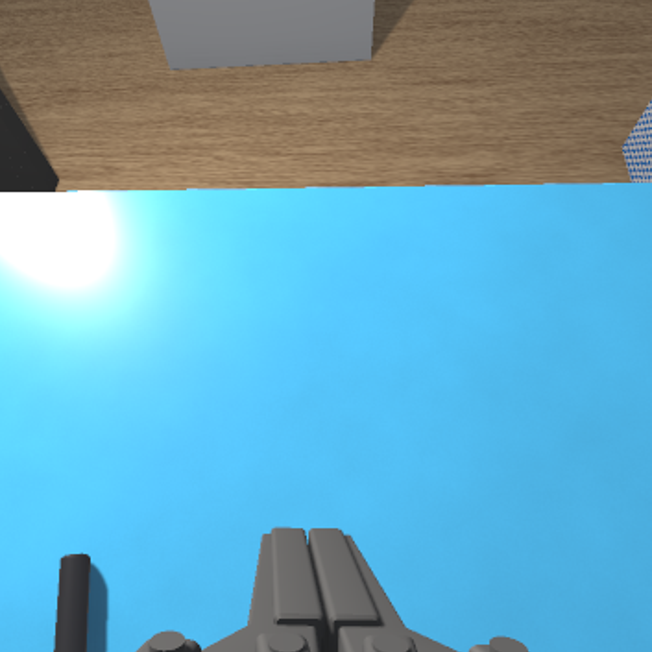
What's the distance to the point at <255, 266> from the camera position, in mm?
218 mm
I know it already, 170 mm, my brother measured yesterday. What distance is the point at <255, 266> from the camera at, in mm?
170 mm
